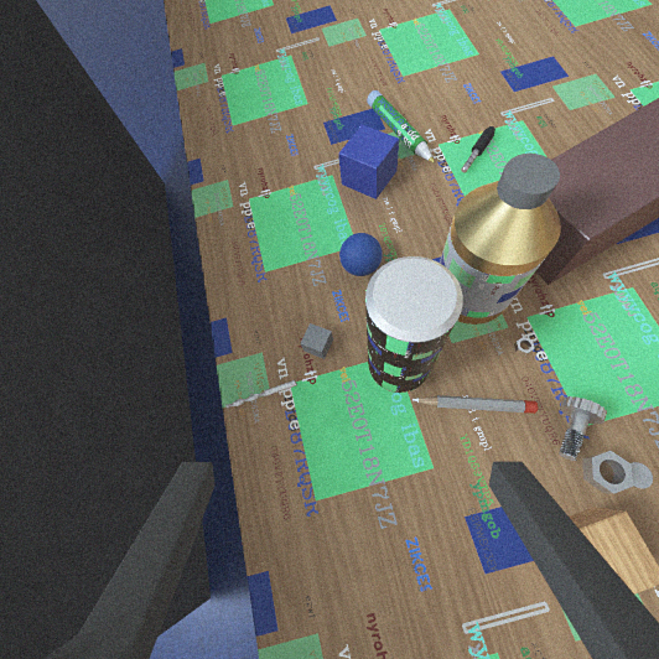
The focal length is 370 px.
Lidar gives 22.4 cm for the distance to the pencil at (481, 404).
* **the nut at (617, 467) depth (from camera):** 20.5 cm
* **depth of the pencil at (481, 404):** 22.4 cm
